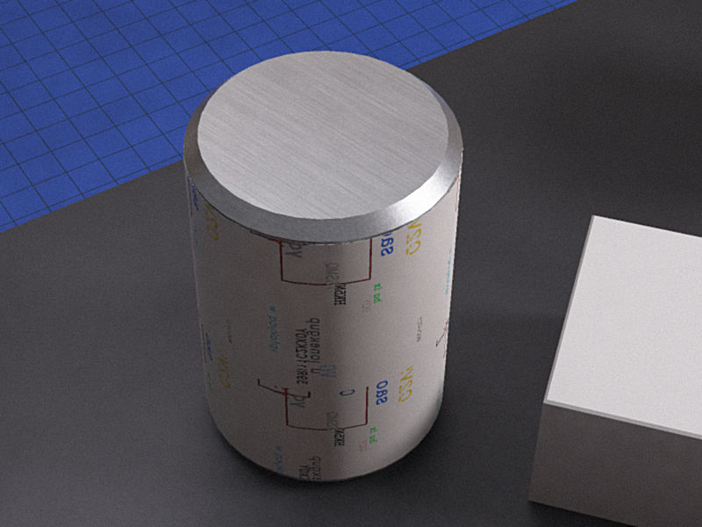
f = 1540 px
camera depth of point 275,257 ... 0.39 m.
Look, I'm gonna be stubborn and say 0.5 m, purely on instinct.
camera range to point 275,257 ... 0.39 m.
